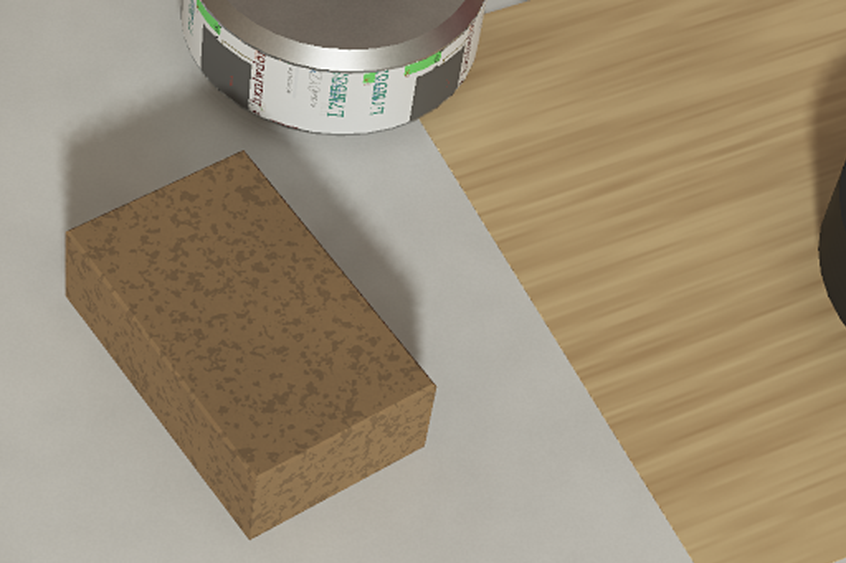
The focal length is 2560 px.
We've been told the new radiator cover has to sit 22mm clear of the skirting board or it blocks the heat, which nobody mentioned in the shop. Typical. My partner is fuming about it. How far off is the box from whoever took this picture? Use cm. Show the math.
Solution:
Actual span ≈ 9.2 cm
Edges: (142, 196), (356, 481)
Span in pixels = √((356 - 142)² + (481 - 196)²) = 356 px
Depth = focal length · actual span / span in pixels = 2560 · 9.2 / 356 = 66.2 cm
